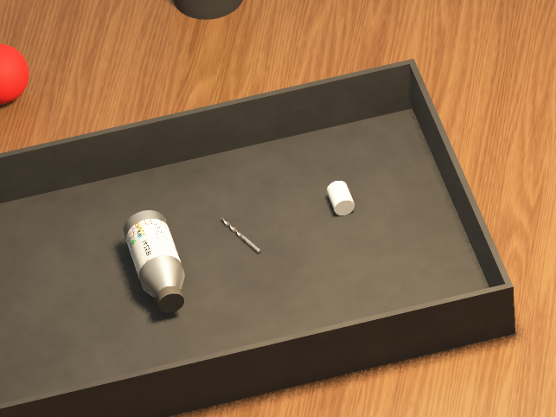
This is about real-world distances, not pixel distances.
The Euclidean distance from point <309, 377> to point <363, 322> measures 0.09m.
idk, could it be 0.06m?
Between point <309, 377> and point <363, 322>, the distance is 0.09m.
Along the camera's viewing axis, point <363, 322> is 4.66m out.
